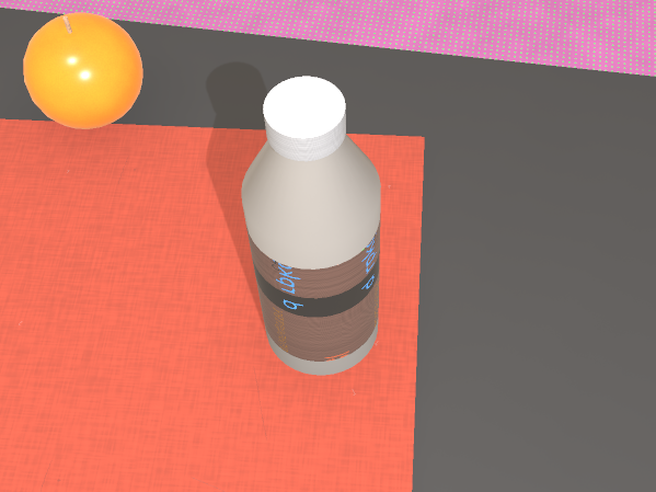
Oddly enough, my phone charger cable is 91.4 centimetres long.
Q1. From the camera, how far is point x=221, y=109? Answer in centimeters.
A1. approximately 56.8 centimetres

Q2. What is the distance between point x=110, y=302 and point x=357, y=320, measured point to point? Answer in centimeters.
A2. approximately 14 centimetres

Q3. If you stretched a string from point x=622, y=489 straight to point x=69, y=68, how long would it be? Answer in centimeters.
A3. approximately 35 centimetres

